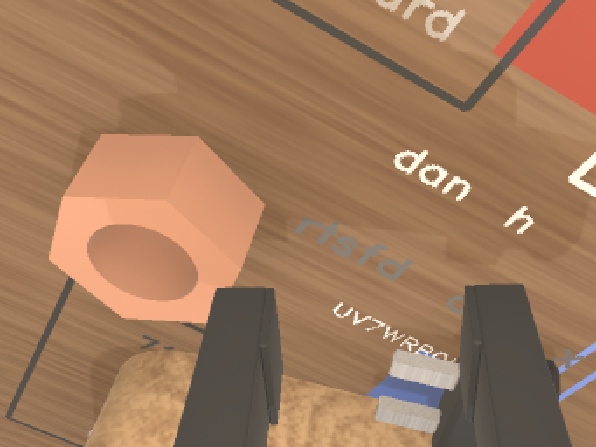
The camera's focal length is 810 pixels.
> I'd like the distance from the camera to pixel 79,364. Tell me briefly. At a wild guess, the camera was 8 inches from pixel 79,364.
Maybe 10 inches.
